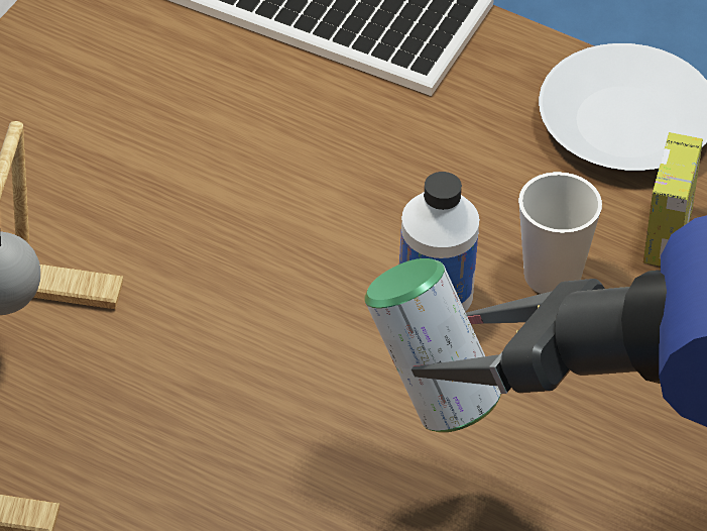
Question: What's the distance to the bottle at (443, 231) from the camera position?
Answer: approx. 9.4 ft

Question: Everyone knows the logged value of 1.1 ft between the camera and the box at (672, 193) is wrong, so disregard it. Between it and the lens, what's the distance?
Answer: approx. 9.6 ft

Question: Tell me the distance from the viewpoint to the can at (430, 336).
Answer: approx. 8.9 ft

